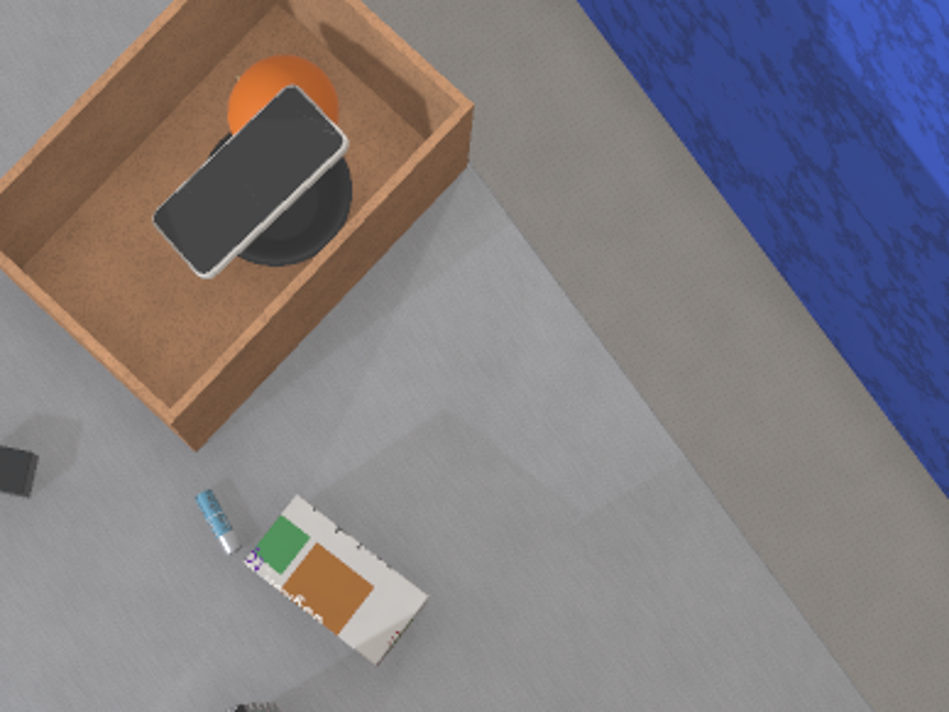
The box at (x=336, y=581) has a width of 0.06m.
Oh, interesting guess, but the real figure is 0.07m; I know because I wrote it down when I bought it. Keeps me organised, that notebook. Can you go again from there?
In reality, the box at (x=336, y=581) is 0.07m wide.
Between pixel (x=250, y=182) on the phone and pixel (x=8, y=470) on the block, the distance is 0.34m.
